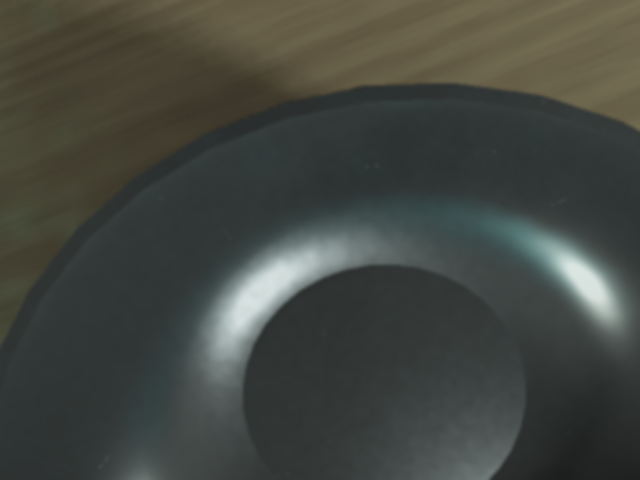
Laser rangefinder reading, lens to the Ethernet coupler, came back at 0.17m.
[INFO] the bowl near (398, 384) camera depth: 0.26m
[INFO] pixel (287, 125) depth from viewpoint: 0.2m
